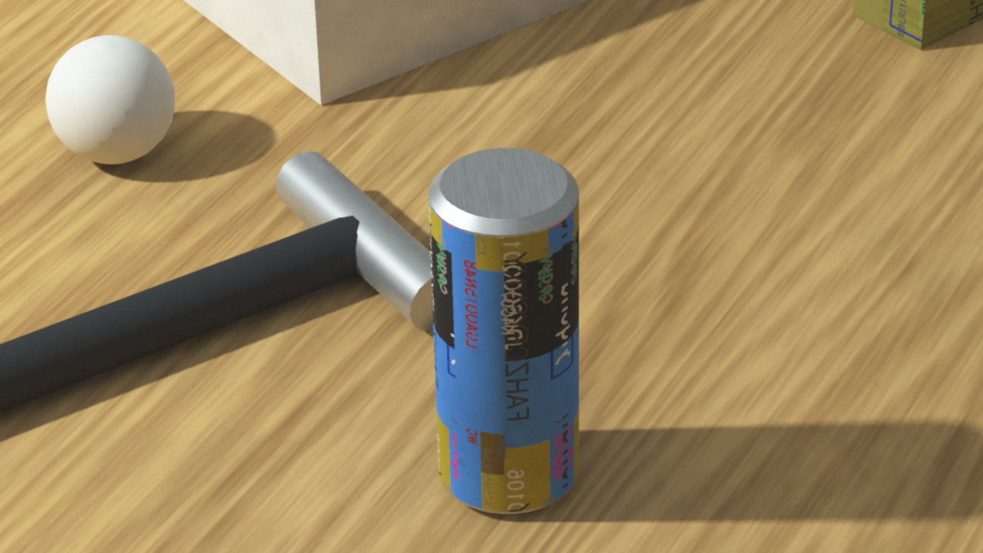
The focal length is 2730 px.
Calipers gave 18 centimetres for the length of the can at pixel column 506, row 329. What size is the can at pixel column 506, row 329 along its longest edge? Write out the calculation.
Actual span ≈ 18.0 cm (your figure)
Answer: 18.0 cm
